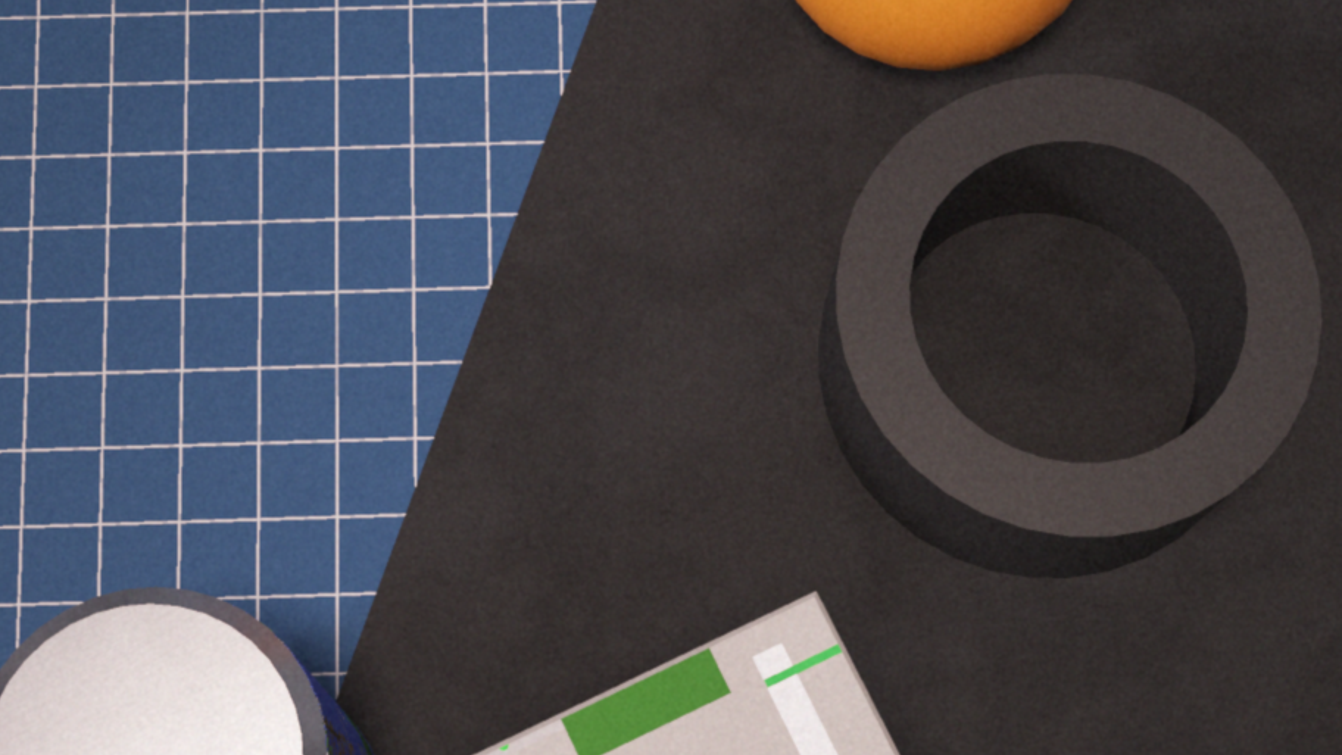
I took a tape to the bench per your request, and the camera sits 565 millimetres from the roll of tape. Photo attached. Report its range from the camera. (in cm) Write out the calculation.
Depth = 56.5 cm (your figure)
No estimate is needed, so the answer is 56.5 cm.
